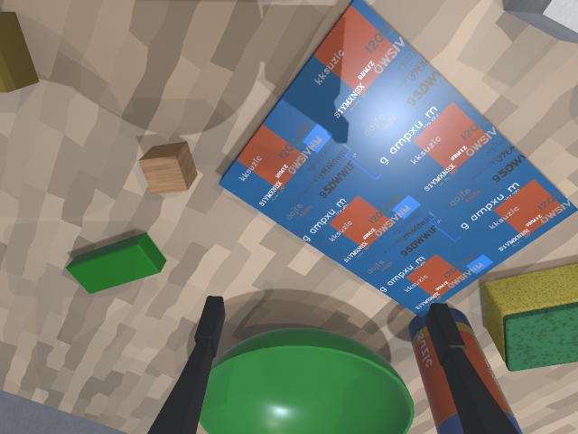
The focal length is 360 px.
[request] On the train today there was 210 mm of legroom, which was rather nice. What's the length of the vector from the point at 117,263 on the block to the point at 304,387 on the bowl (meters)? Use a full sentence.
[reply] Measured in 3D, the distance from the point at 117,263 on the block to the point at 304,387 on the bowl is 0.219 m.
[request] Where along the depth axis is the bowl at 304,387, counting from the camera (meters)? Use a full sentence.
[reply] Measured from the camera, the bowl at 304,387 is 0.357 m away.
